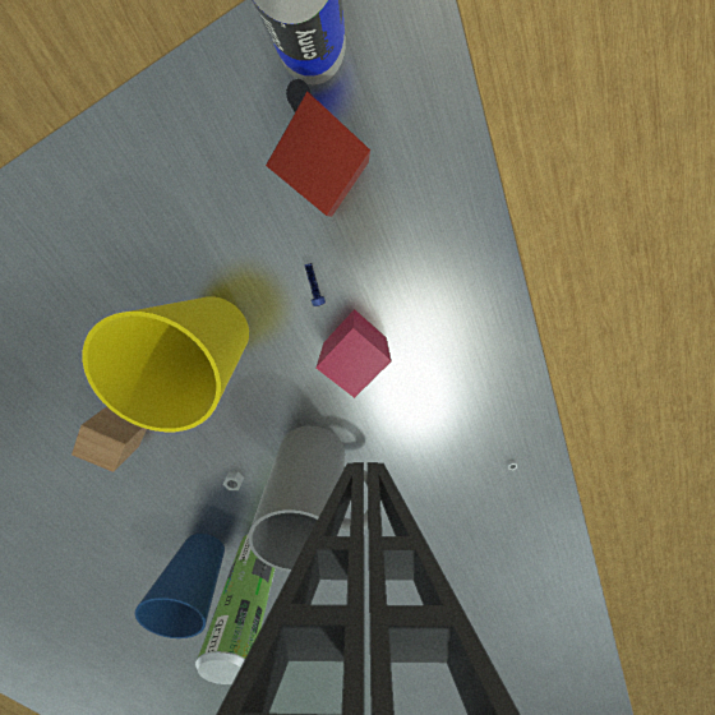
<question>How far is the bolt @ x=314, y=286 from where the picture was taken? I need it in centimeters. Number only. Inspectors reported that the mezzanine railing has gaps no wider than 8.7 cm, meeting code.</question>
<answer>27.8</answer>
